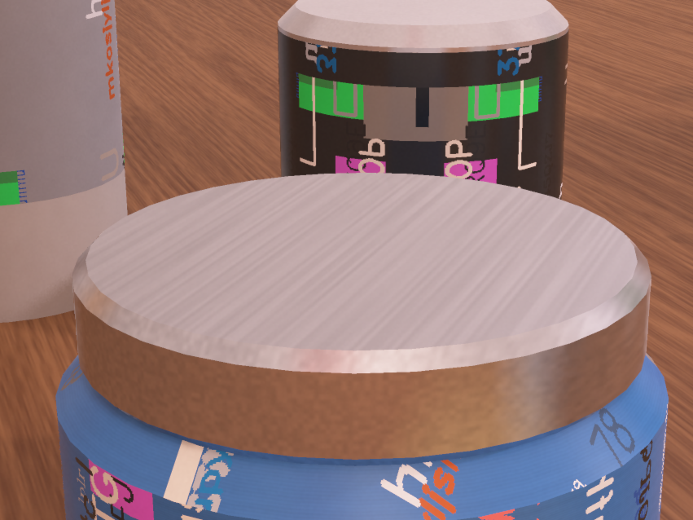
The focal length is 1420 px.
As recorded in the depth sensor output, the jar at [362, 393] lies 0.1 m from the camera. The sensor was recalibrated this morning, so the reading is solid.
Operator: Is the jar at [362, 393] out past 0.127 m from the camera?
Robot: No.
